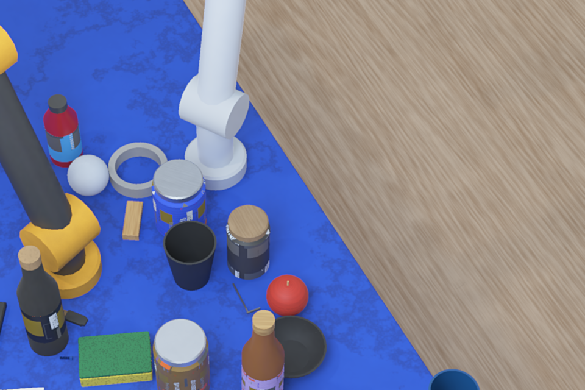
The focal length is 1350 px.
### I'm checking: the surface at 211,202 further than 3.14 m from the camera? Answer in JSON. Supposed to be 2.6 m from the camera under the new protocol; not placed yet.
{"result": false}

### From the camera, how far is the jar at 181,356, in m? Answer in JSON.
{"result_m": 1.87}

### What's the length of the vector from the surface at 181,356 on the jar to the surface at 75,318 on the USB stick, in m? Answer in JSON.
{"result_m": 0.25}

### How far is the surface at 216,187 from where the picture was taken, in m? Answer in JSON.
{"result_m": 2.2}

